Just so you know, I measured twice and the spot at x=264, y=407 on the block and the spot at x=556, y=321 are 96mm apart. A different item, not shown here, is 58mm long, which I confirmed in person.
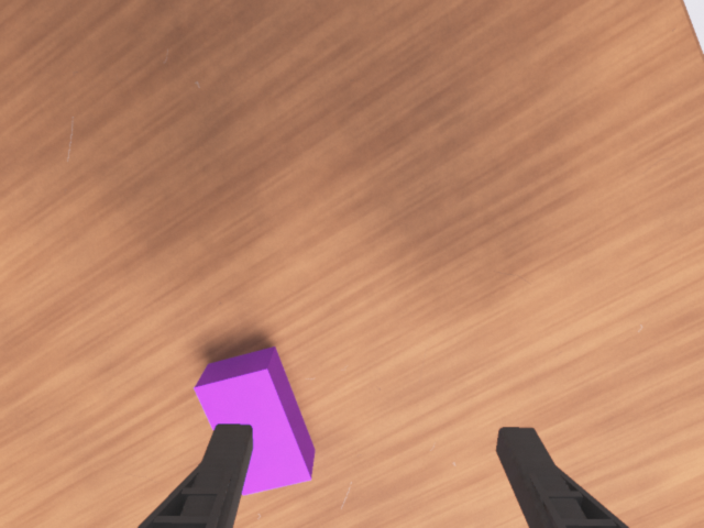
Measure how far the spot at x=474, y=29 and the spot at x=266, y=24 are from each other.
About 55mm.
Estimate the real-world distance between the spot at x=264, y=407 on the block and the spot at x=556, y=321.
96mm.
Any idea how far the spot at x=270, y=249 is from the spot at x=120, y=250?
About 47mm.
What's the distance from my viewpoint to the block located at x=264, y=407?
About 152mm.
